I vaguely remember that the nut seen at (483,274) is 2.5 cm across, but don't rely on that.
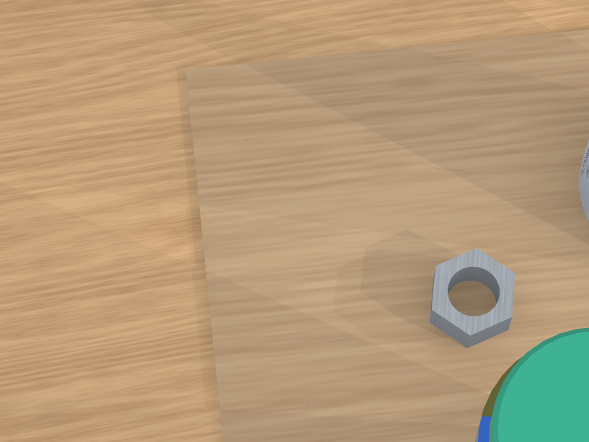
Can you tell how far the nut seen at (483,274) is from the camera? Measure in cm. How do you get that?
True span ≈ 3.2 cm
Edges: (431, 294), (513, 301)
Span in pixels = √((513 - 431)² + (301 - 294)²) = 82 px
Focal length ≈ 2130 px
Distance from the camera = focal length · true span / span in pixels = 2130 · 3.2 / 82 = 83.1 cm
